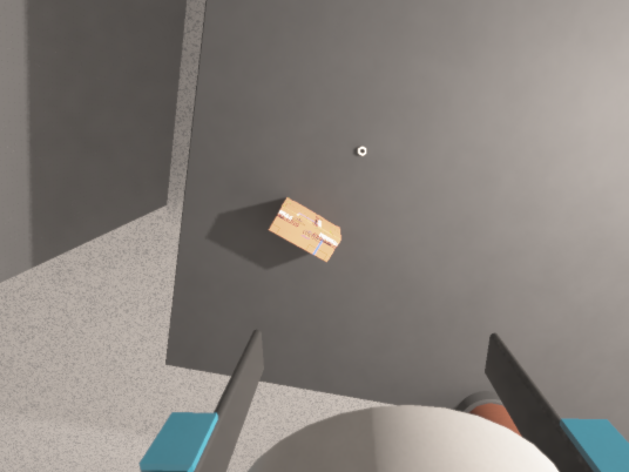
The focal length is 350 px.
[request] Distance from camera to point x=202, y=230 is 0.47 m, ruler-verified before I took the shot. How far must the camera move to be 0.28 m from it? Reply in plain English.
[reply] Going by the figure you gave, it's 0.19 m.
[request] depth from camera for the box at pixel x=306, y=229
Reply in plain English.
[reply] The distance from the camera to the box at pixel x=306, y=229 is 0.406 m.
